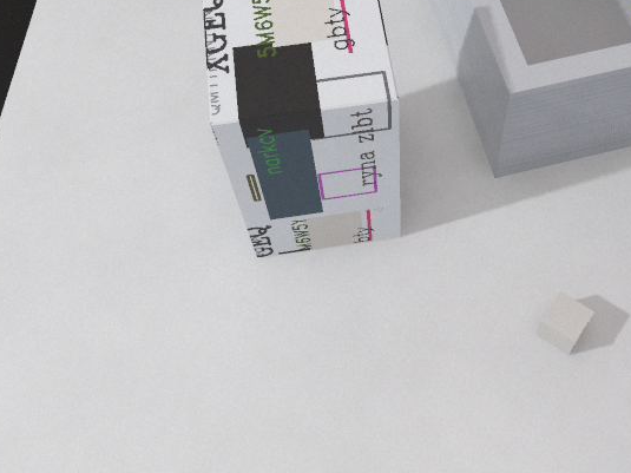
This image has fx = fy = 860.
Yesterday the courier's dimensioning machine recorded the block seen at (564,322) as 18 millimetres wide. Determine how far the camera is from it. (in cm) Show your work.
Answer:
Physical size = 1.8 cm (your figure)
Edges: (546, 311), (581, 333)
Apparent size = √((581 - 546)² + (333 - 311)²) = 41 px
Distance = focal length × physical size / apparent size = 860 × 1.8 / 41 = 37.8 cm
